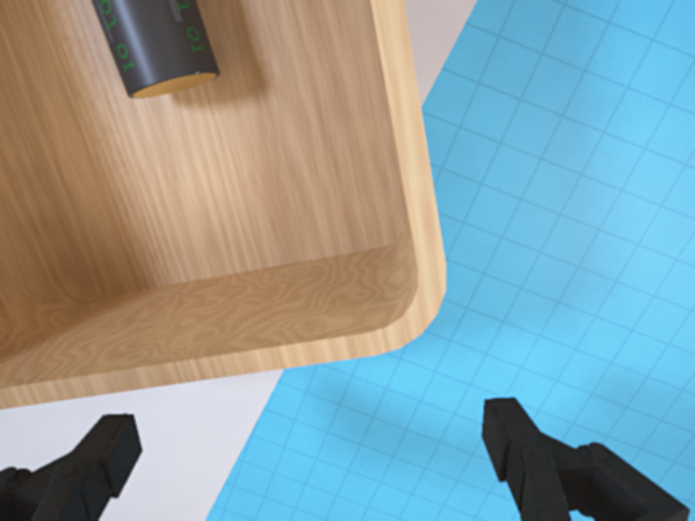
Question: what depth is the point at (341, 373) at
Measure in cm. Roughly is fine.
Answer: ~23 centimeters

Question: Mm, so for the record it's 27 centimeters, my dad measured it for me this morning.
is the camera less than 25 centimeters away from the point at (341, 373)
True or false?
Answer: false

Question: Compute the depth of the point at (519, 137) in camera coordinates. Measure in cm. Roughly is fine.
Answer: ~22 centimeters

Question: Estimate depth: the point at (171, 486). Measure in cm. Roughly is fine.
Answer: ~30 centimeters

